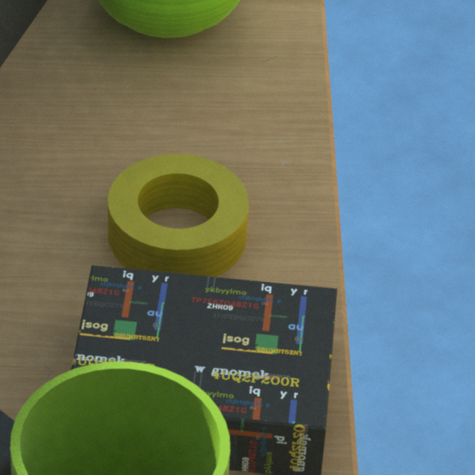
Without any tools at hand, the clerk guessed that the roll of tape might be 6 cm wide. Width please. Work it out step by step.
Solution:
Distance from the camera ~ 85.9 cm
Endpoints: (108, 206), (247, 220)
Apparent size = sqrt((247 - 108)**2 + (220 - 206)**2) = 140 px
Focal length ~ 2190 px
True size = distance from the camera * apparent size / focal length = 85.9 * 140 / 2190 = 5.5 cm
